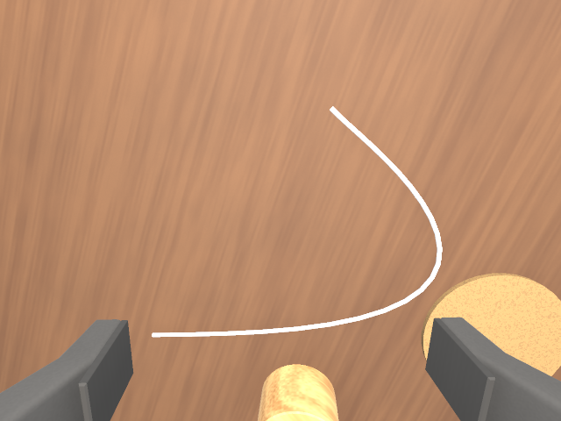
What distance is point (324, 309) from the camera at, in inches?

9.4 in

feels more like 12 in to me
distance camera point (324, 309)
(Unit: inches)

9.4 in

